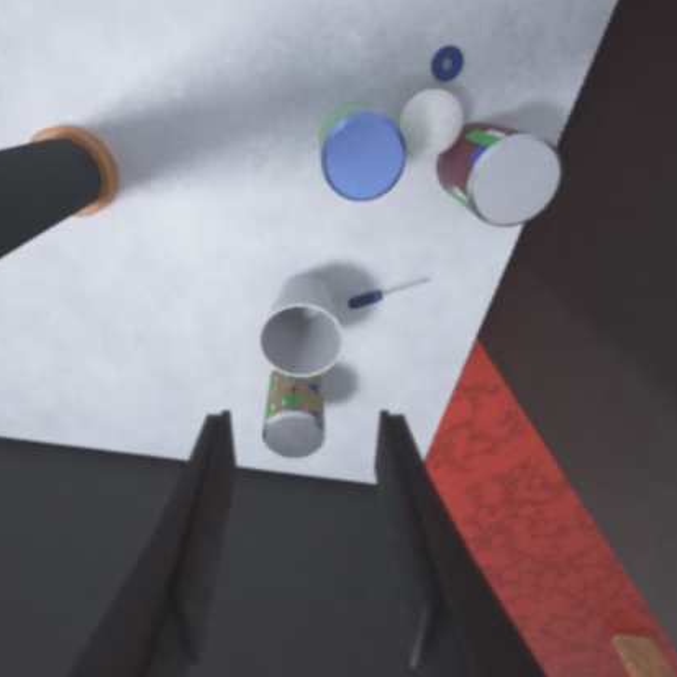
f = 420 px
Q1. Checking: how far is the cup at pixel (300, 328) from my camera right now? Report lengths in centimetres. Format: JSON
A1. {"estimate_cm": 51.4}

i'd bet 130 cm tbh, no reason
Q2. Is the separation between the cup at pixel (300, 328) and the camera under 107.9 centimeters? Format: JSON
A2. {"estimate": true}

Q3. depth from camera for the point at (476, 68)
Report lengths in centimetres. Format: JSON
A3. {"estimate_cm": 40.4}

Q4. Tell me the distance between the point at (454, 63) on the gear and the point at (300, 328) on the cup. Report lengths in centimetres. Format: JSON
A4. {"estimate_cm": 30.9}

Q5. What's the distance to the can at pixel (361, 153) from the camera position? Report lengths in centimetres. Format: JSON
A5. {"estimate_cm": 32.2}

